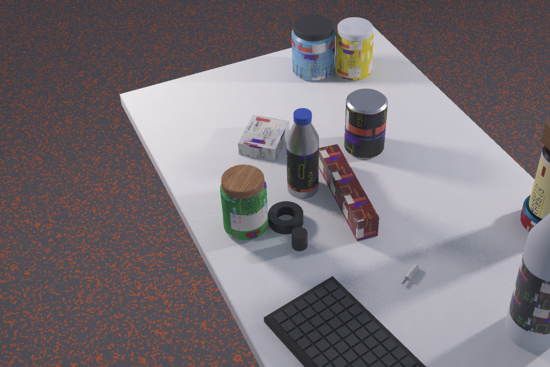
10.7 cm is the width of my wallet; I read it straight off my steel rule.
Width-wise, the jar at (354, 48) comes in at 7.4 cm.
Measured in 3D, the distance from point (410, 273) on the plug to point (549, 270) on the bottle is 26 cm.
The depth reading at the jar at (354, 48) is 157.2 cm.
